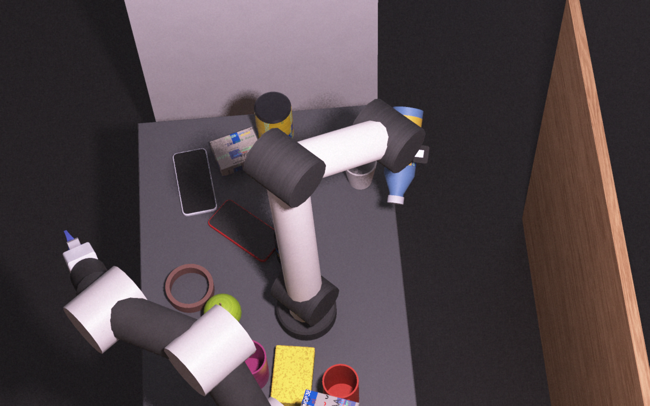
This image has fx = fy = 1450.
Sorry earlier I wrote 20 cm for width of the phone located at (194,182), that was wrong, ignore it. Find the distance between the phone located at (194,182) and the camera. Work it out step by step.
Real size ≈ 6.8 cm
Endpoints: (177, 185), (211, 179)
Apparent size = √((211 - 177)² + (185 - 179)²) = 35 px
Distance = focal length × real size / apparent size = 1450 × 6.8 / 35 = 281.7 cm
